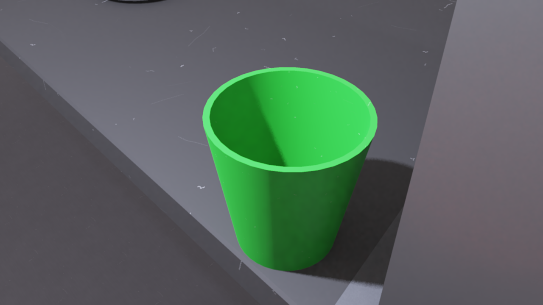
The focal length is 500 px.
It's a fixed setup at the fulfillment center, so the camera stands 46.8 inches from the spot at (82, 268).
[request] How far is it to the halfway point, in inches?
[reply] It works out to 23.4 inches.
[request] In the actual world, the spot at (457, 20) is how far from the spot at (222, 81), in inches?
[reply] Straight line: 9.3 inches.
